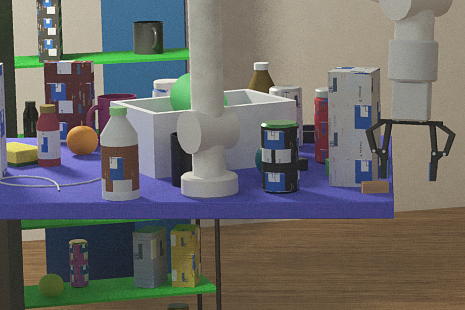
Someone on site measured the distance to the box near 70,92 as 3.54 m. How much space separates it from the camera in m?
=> 3.54 m.
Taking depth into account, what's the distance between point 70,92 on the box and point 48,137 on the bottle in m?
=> 0.29 m.
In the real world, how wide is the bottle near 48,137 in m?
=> 0.04 m.
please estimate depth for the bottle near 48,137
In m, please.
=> 3.27 m.
